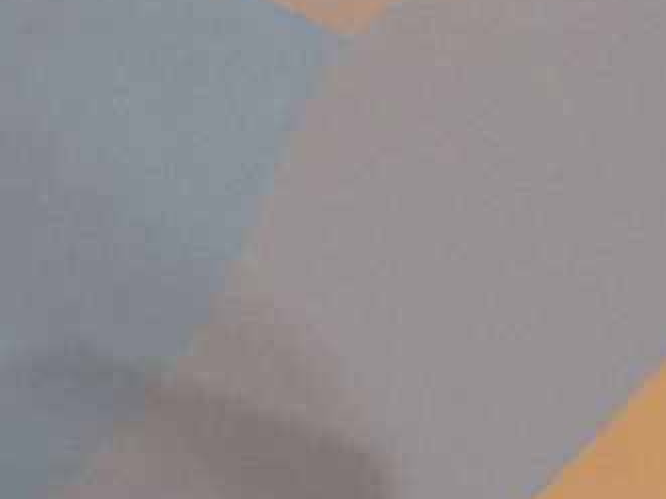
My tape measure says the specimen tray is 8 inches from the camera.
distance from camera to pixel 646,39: 7 inches
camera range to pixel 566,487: 6 inches
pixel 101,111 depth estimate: 6 inches
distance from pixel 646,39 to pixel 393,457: 3 inches
